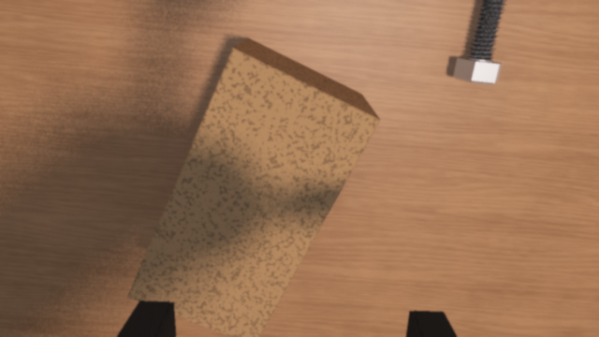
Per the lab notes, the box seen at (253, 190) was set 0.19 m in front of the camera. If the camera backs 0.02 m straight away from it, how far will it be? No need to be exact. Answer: 0.21 m.
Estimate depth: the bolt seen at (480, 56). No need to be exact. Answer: About 0.21 m.
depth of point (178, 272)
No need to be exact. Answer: About 0.2 m.
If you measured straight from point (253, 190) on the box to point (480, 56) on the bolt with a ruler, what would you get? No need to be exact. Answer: About 0.12 m.
